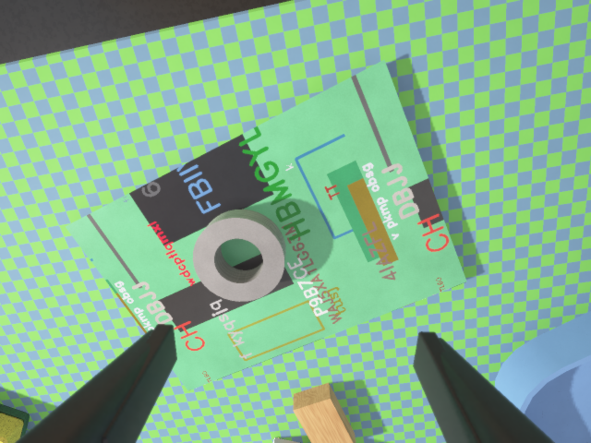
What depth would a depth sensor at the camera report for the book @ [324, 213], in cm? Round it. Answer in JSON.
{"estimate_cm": 22}
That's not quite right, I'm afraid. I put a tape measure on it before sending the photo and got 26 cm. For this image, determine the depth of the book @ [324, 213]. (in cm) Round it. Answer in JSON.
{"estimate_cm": 26}
